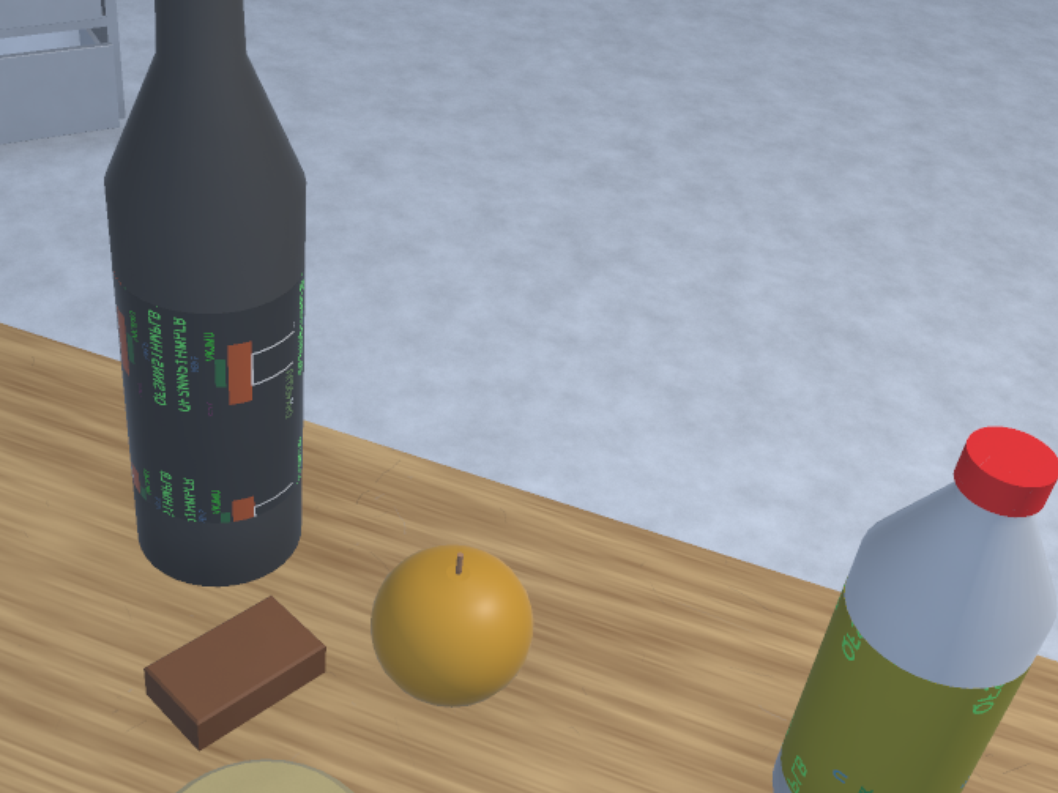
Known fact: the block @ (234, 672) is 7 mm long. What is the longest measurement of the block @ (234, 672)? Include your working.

7 mm can't be right, so I'll go by the picture.
Distance from the camera ≈ 55.6 cm
Edge pixels: (165, 713), (304, 626)
Span in the image = √((304 − 165)² + (713 − 626)²) = 164 px
Focal length ≈ 1350 px
Actual span = distance from the camera × span in the image / focal length = 55.6 × 164 / 1350 = 6.8 cm
